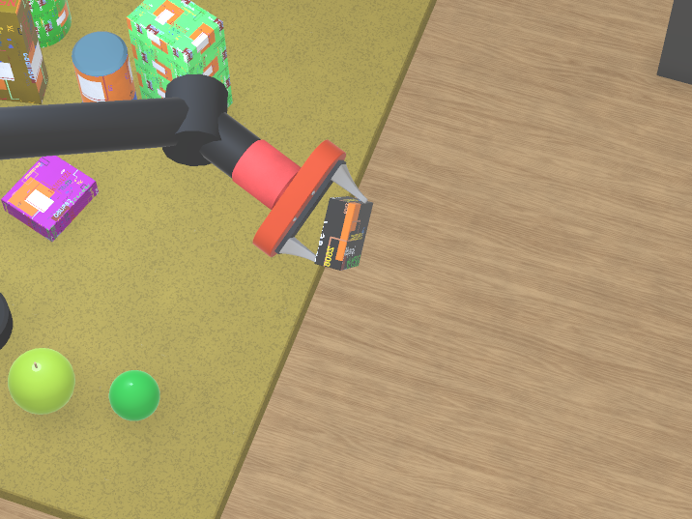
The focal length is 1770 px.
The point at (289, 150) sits 7.1ft from the camera.
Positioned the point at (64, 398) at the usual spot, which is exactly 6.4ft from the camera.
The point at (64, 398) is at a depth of 6.4ft.
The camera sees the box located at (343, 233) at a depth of 6ft.
